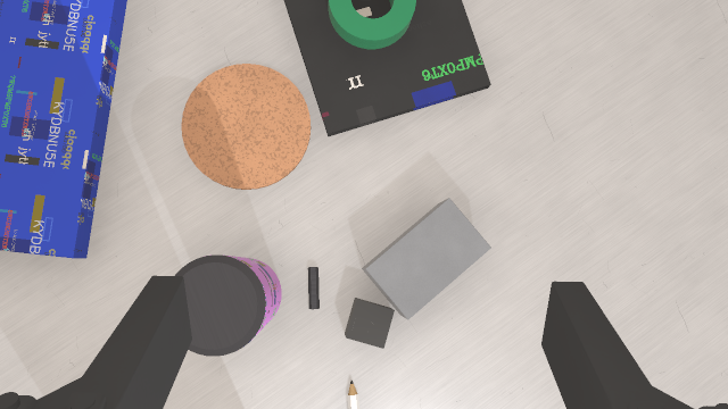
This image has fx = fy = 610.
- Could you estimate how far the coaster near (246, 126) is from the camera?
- 0.458 metres
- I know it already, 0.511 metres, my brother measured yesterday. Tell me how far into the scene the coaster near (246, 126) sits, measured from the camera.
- 0.511 metres
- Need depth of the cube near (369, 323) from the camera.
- 0.475 metres
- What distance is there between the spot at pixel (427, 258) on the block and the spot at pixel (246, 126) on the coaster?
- 0.187 metres
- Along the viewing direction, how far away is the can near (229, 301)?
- 0.354 metres
